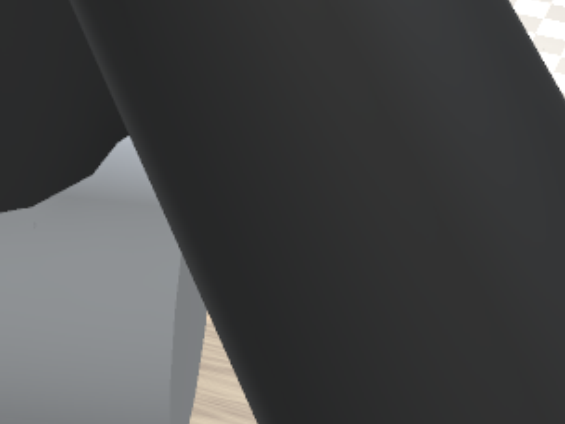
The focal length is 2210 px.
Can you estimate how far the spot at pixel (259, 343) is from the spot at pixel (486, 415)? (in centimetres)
4.1
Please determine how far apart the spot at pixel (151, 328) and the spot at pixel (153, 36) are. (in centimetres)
14
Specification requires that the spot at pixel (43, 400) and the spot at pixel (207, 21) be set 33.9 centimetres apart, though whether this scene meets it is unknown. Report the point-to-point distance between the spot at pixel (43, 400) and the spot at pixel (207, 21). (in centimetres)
17
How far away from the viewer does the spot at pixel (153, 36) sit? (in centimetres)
33.8
